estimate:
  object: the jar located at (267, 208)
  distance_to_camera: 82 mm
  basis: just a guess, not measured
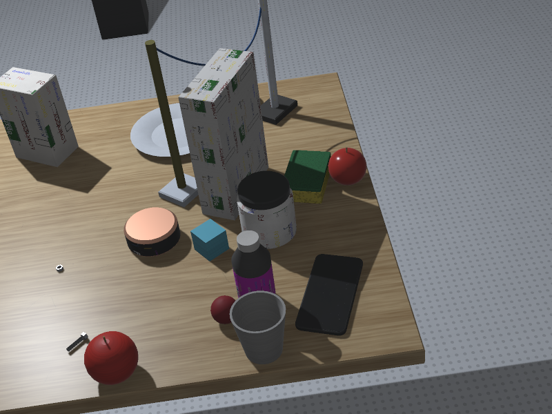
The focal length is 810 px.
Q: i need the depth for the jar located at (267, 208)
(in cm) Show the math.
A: True span: about 11.9 cm
Opposite edges: (261, 171), (270, 248)
Span in the image = sqrt((270 - 261)^2 + (248 - 171)^2) = 78 px
Distance = focal length * true span / span in the image = 810 * 11.9 / 78 = 123.6 cm
